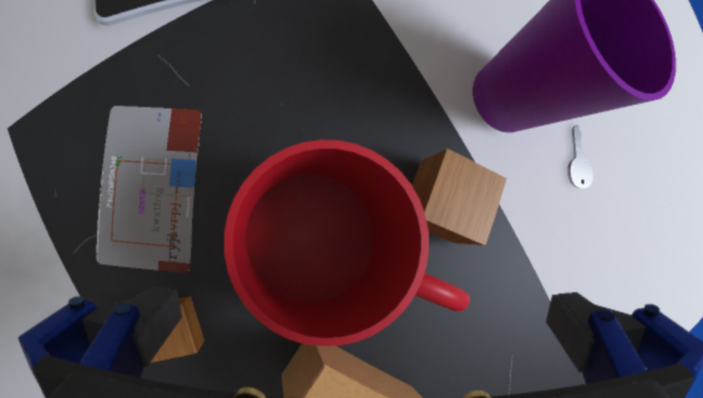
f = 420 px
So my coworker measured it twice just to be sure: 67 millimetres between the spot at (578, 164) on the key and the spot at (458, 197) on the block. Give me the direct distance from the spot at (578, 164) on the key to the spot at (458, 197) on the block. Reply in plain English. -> Measured point to point, the spot at (578, 164) on the key and the spot at (458, 197) on the block are 67 millimetres apart.
